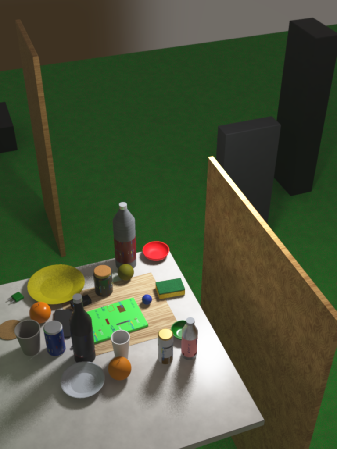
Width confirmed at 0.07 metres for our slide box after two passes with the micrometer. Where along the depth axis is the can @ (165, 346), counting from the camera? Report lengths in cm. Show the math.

Actual size: about 5.1 cm
Edges: (158, 346), (173, 346)
Size in pixels = 173 - 158 = 15 px
Focal length: about 600 px
Depth = focal length * actual size / size in pixels = 600 * 5.1 / 15 = 204.0 cm
